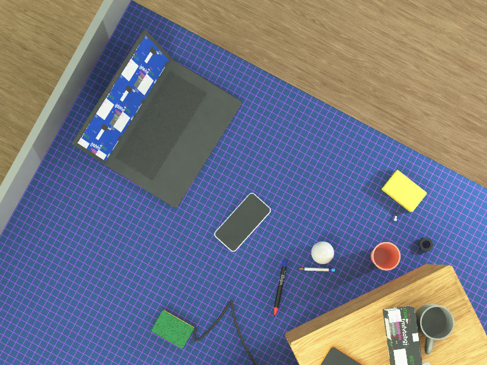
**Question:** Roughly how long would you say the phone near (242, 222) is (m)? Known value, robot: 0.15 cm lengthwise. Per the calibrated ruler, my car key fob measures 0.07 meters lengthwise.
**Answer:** It looks closer to 0.15 meters, so I'd double-check that 0.15 cm.

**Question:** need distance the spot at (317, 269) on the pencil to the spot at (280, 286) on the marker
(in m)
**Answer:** 0.1 meters

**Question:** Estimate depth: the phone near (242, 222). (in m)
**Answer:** 2.53 meters

